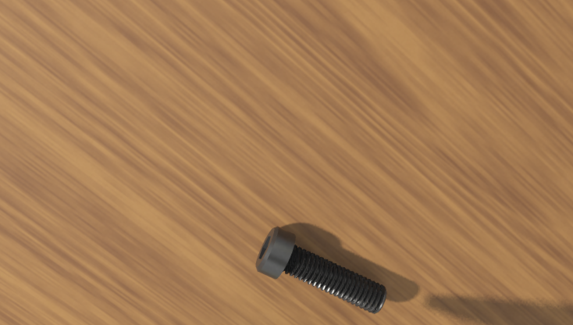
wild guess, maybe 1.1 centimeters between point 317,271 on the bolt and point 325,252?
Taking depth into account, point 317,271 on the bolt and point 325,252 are 1.3 centimeters apart.
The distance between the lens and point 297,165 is 14.7 centimeters.
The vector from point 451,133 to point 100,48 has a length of 11 centimeters.
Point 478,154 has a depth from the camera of 14.5 centimeters.
